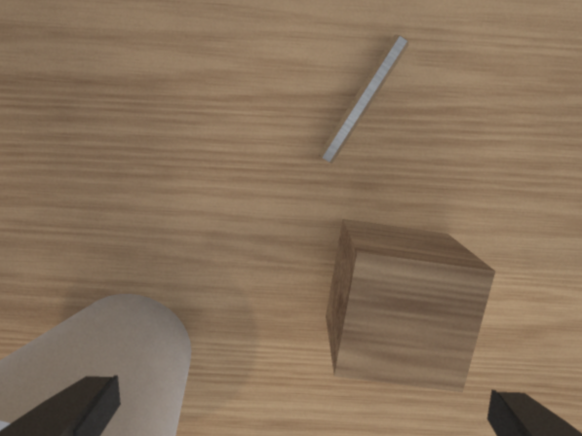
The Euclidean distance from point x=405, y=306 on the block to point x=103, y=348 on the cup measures 4.3 inches.
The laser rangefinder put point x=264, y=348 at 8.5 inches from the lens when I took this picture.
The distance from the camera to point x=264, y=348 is 8.5 inches.
